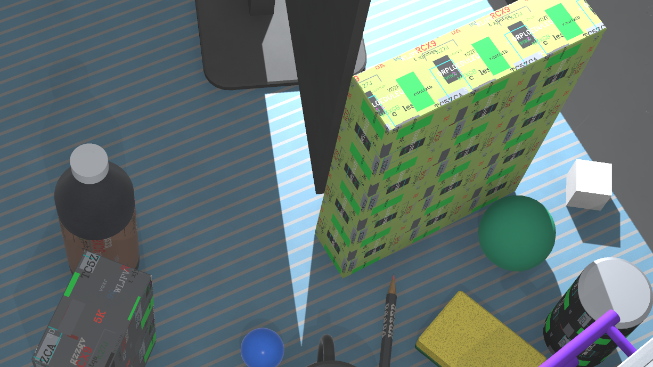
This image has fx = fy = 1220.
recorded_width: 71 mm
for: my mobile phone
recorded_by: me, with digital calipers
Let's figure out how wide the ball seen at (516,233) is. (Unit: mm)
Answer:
71 mm
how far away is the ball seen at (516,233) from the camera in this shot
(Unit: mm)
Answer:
1128 mm
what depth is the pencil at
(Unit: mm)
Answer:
1137 mm
